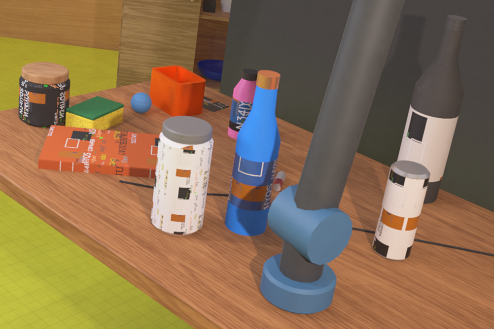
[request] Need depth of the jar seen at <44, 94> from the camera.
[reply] About 1.3 m.
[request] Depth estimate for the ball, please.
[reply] About 1.43 m.
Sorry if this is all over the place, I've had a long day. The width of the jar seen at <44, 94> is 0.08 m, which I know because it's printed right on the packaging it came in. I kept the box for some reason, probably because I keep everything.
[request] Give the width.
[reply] 0.08 m.
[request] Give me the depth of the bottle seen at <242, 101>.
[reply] About 1.29 m.
